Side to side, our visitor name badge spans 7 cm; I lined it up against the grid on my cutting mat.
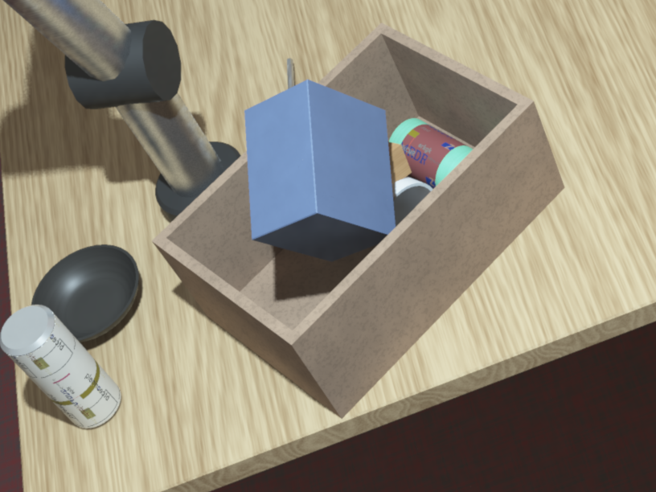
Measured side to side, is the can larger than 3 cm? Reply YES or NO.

YES

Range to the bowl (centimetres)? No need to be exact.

~147 cm

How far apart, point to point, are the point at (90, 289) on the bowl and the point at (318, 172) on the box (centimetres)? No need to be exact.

~37 cm

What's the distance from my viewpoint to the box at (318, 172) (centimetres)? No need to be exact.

~121 cm

